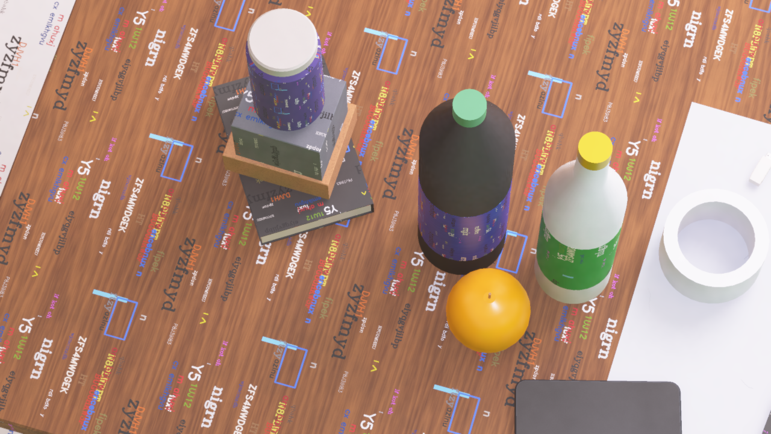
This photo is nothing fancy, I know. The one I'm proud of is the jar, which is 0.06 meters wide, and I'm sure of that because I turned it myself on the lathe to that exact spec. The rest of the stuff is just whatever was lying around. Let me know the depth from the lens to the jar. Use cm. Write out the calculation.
Physical size ≈ 6.0 cm, as given
Edges: (249, 72), (322, 66)
Size in pixels = √((322 - 249)² + (72 - 66)²) = 73 px
Focal length ≈ 2330 px
Distance from the camera = focal length · physical size / size in pixels = 2330 · 6.0 / 73 = 191.5 cm
